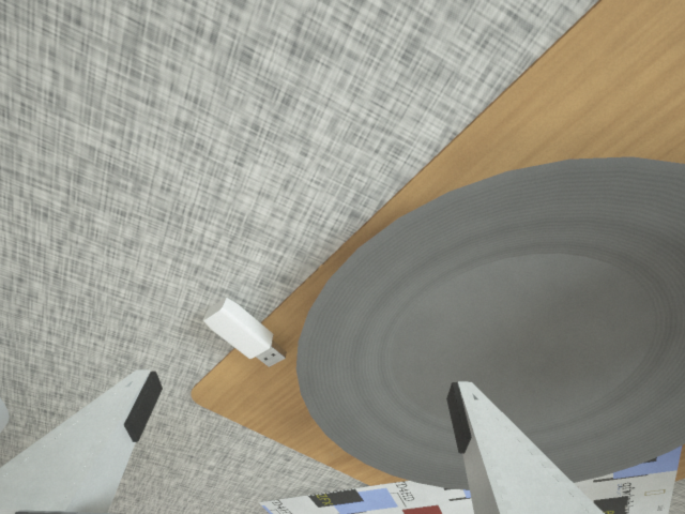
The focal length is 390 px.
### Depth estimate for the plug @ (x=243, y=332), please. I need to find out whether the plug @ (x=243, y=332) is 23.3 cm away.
18.5 cm.

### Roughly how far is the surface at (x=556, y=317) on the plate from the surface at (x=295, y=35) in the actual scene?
16.2 cm.

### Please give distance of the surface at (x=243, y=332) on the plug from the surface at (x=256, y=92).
10.7 cm.

